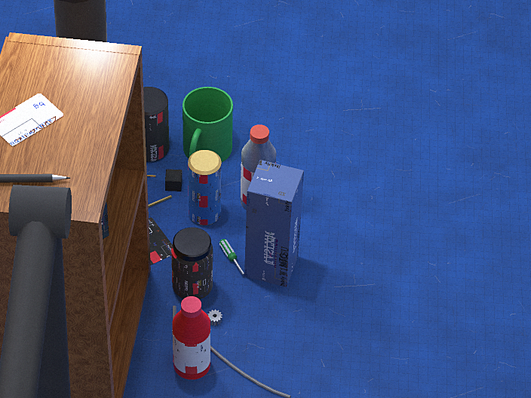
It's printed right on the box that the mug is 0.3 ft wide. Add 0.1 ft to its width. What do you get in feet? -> 0.4 ft
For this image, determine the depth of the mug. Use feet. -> 10.7 ft
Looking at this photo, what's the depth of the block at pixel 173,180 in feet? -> 10.3 ft
